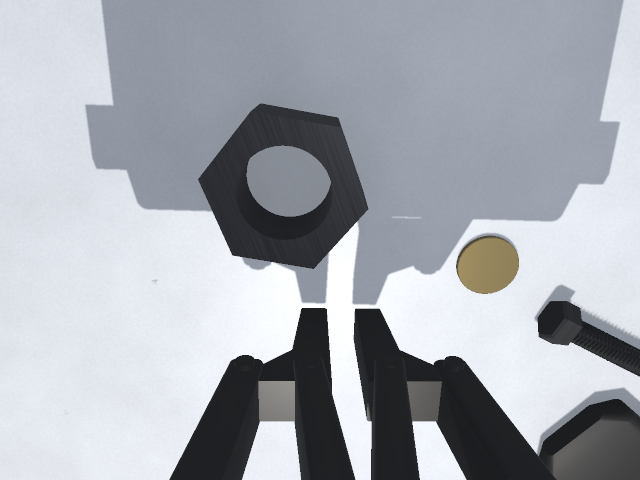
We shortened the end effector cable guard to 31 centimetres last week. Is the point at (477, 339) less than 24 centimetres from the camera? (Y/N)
Y

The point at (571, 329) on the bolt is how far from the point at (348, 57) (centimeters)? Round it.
10 centimetres

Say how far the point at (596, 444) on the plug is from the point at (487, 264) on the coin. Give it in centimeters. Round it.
7 centimetres

